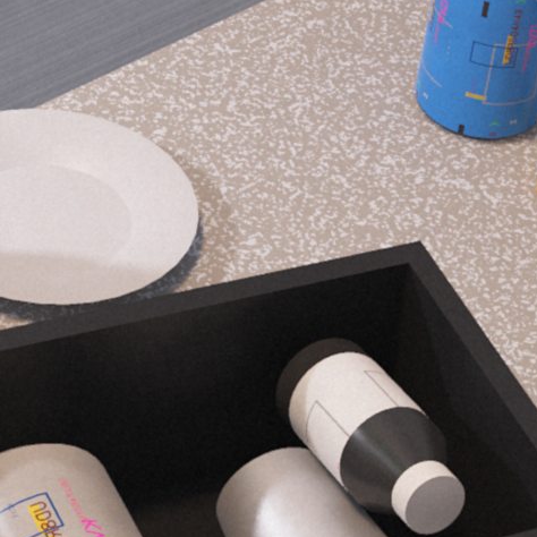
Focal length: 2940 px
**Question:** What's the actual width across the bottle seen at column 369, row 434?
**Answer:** 0.05 m

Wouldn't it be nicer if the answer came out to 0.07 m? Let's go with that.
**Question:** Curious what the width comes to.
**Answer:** 0.05 m

